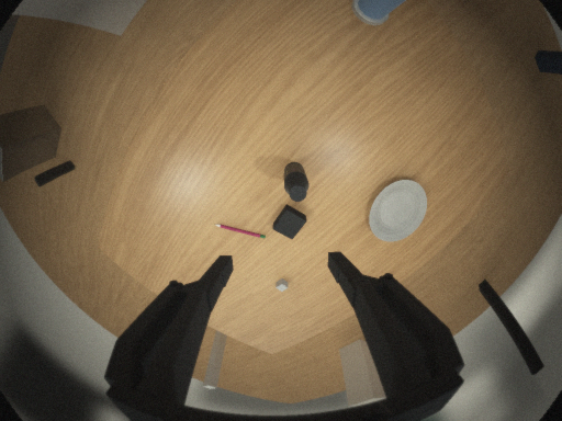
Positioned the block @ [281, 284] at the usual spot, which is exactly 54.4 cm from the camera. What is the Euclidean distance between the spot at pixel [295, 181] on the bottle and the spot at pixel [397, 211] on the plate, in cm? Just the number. 30.5
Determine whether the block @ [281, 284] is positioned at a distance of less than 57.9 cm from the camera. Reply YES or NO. YES
